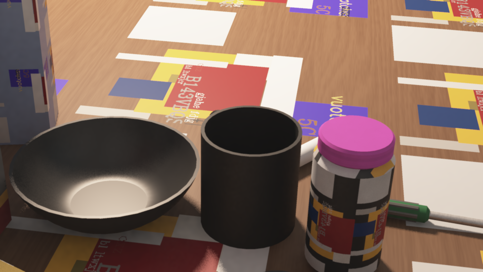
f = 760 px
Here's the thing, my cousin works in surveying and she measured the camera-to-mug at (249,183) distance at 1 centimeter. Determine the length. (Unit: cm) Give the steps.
1 centimeter can't be right, so I'll go by the picture.
Depth ≈ 63.4 cm
Opposite edges: (251, 105), (251, 249)
Apparent size = 249 - 105 = 144 px
Physical size = depth * apparent size / focal length = 63.4 * 144 / 760 = 12.0 cm
